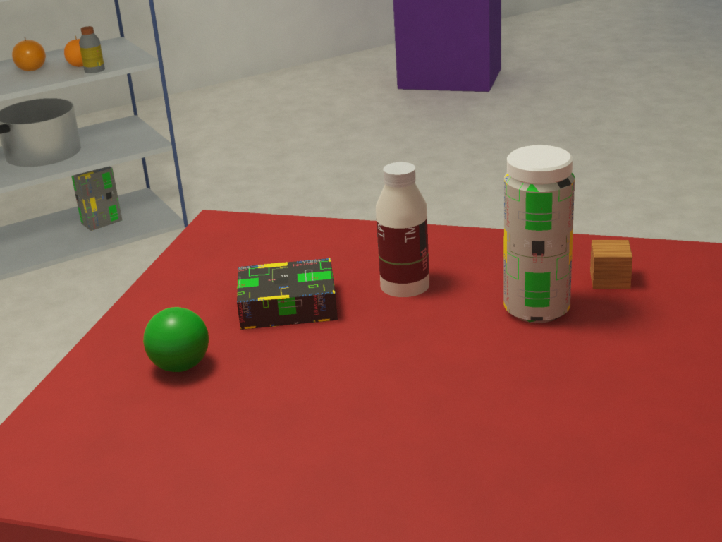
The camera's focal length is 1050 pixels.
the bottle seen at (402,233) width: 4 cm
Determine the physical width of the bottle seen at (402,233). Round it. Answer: 4 cm.
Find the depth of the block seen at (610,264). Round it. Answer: 85 cm.
